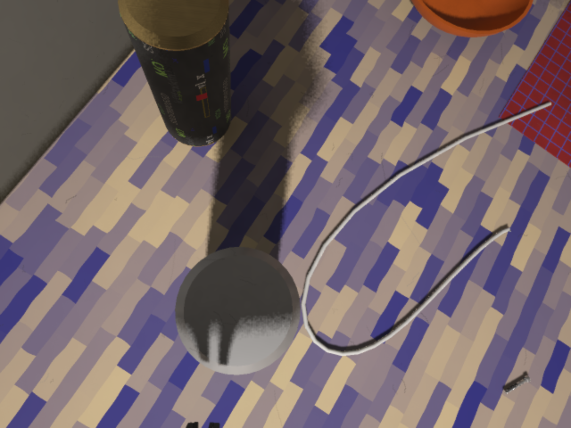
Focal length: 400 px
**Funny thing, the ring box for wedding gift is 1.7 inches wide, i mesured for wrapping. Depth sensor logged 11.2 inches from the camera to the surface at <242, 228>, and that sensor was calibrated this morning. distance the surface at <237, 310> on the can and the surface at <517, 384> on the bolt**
9.4 inches

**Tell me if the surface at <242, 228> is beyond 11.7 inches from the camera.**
no

